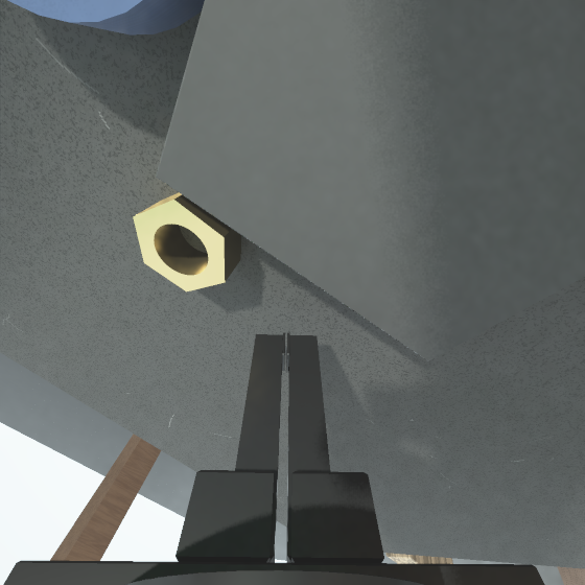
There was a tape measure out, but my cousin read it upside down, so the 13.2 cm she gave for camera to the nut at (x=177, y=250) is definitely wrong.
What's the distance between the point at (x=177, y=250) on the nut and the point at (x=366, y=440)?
Approximately 19.7 cm
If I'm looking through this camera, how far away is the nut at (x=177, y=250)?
Approximately 13 cm
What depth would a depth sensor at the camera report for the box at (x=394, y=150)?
Approximately 7.6 cm
